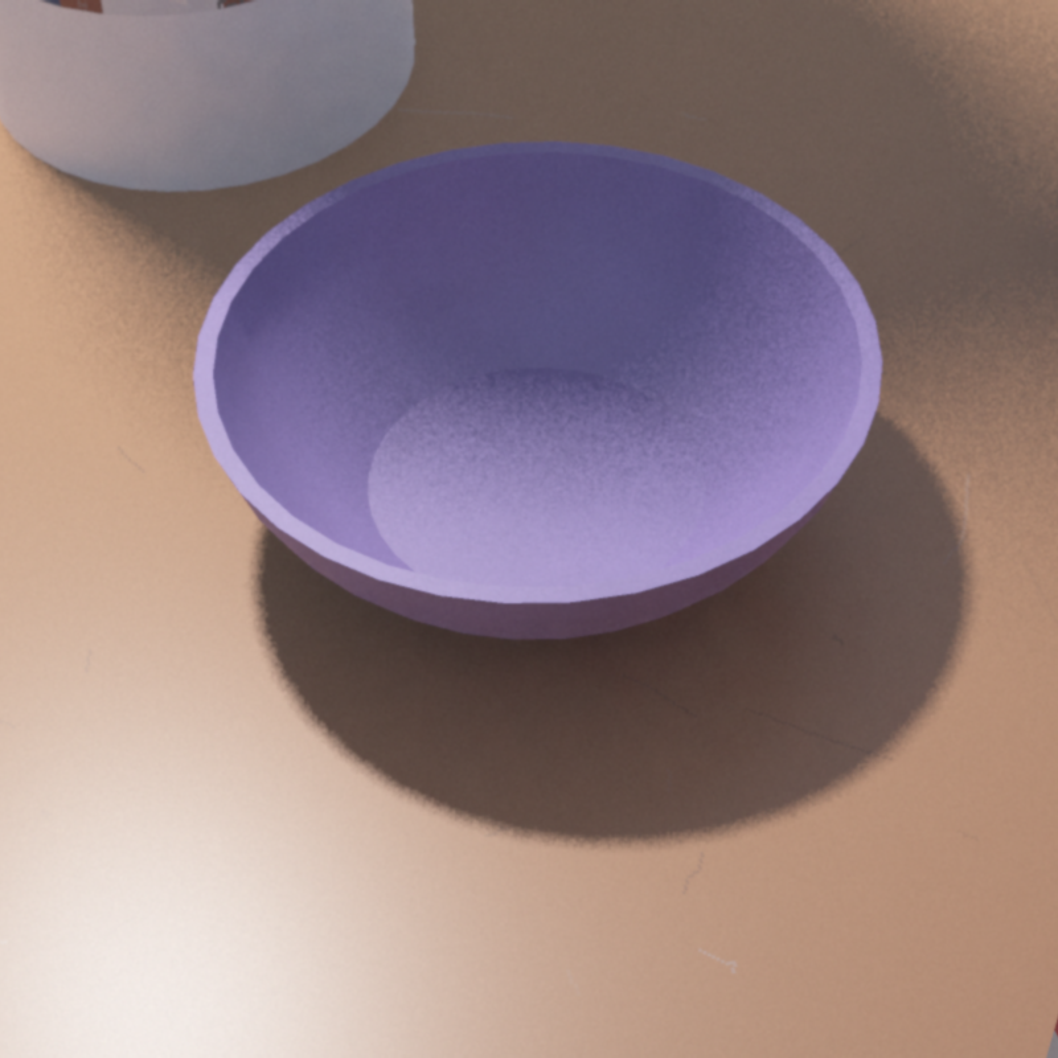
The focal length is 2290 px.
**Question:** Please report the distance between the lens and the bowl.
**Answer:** 15.5 inches.

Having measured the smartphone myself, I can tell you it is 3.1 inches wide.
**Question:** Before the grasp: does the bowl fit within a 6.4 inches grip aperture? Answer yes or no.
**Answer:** Yes.

